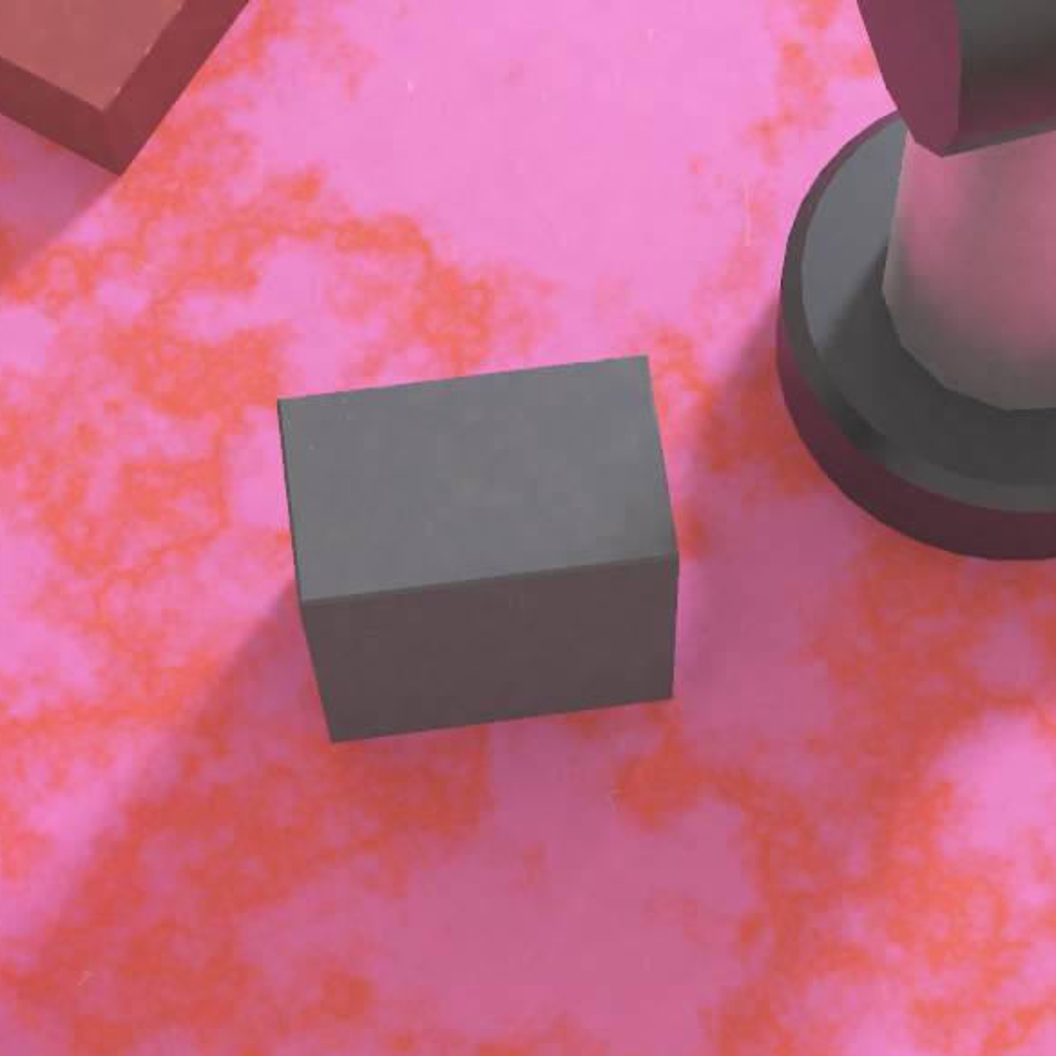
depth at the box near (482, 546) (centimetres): 62.5
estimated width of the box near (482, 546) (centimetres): 7.1
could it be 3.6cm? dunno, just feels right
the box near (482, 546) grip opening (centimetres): 7.1
